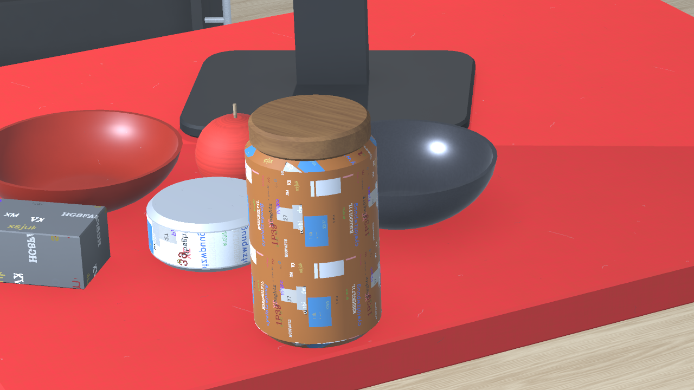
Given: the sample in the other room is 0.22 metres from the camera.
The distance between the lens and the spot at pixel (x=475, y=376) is 2.92 metres.
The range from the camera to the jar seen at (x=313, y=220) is 1.32 metres.
